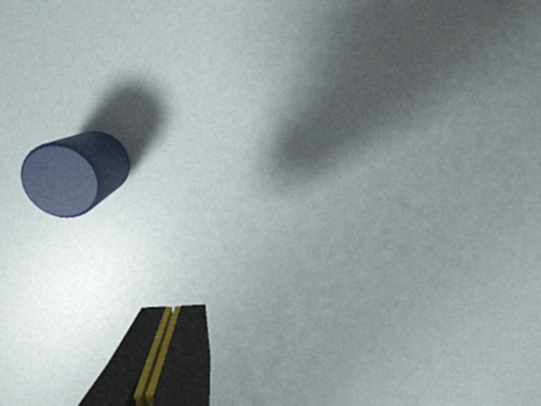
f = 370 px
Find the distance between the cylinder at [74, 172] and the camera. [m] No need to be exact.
0.13 meters.
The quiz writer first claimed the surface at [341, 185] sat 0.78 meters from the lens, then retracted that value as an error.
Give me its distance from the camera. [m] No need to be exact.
0.18 meters.
